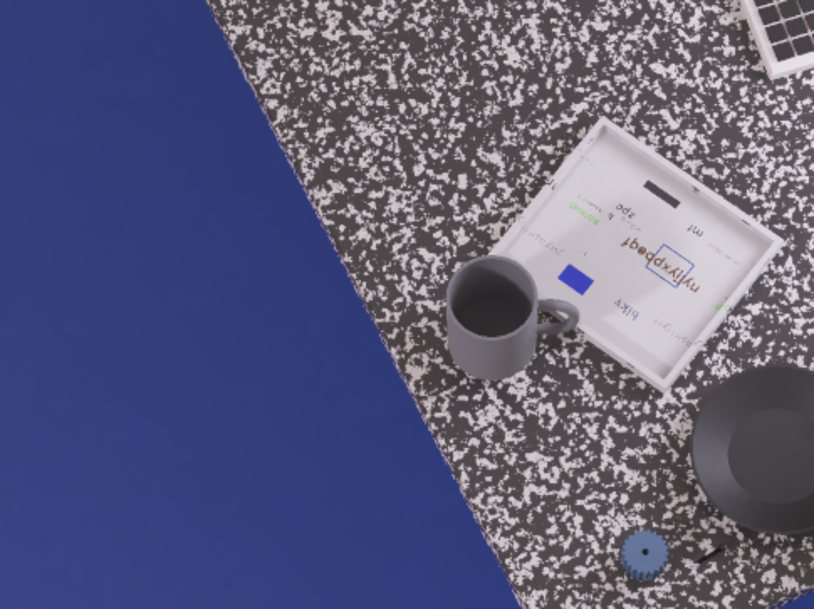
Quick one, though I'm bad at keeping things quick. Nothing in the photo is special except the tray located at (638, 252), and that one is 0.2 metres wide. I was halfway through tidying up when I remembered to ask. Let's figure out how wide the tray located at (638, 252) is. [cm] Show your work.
Real size = 20.0 cm, as given
So the width is 20.0 cm.
